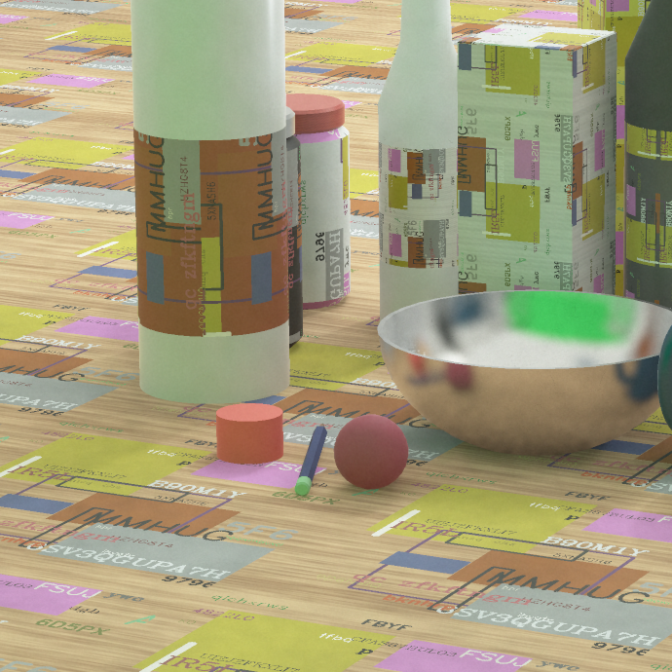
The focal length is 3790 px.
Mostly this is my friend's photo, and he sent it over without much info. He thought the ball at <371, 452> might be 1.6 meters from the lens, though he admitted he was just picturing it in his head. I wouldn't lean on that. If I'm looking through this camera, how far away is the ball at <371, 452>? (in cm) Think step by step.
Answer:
True size ~ 3.9 cm
Edges: (334, 451), (407, 451)
Apparent size = 407 - 334 = 73 px
Depth = focal length * true size / apparent size = 3790 * 3.9 / 73 = 202.5 cm
